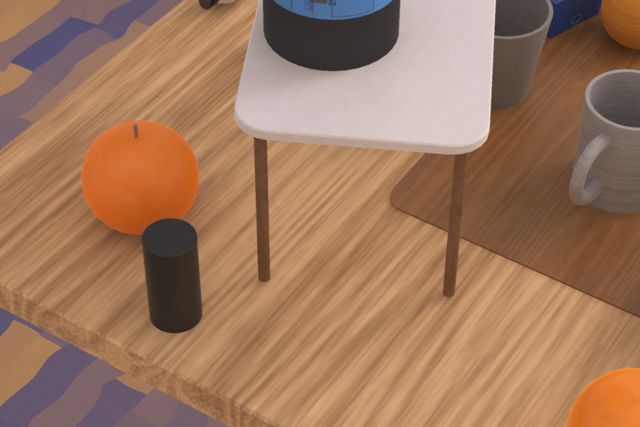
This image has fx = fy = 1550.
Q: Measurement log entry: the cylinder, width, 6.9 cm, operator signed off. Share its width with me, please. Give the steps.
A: True size = 6.9 cm (as stated)
No estimate is needed, so the answer is 6.9 cm.
